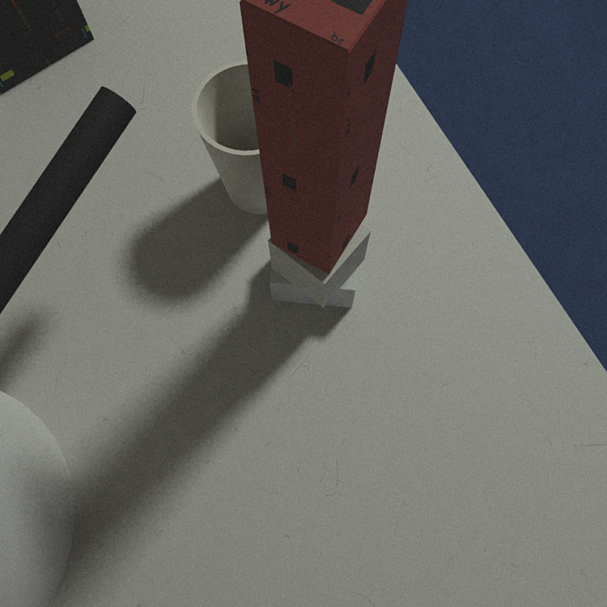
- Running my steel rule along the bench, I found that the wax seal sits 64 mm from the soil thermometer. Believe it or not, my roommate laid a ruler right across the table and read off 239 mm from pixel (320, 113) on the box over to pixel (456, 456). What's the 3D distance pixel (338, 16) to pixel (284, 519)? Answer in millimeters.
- 274 mm
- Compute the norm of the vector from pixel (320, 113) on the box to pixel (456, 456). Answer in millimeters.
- 239 mm
